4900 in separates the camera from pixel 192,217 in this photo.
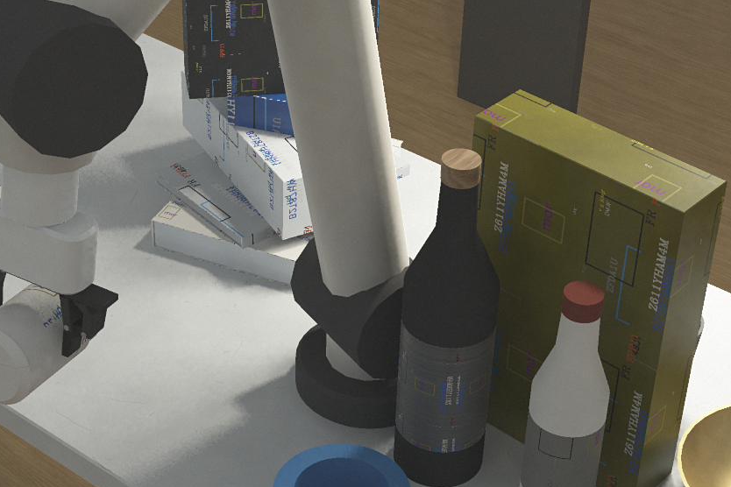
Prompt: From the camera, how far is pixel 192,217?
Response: It looks closer to 64 in, so I'd double-check that 4900 in.

